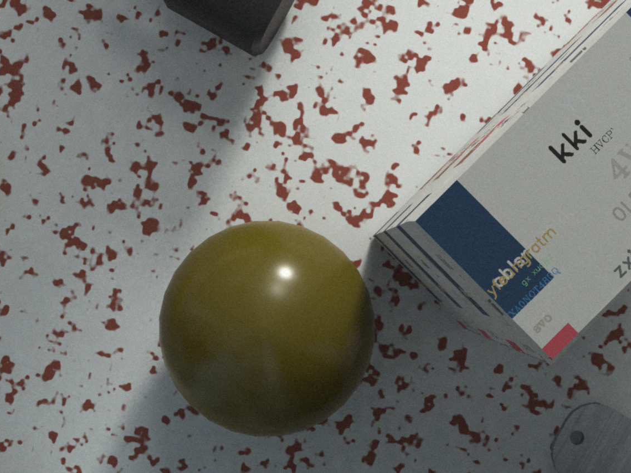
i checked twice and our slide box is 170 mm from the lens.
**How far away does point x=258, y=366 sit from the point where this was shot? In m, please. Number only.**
0.392

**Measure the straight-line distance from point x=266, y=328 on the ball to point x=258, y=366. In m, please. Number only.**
0.01

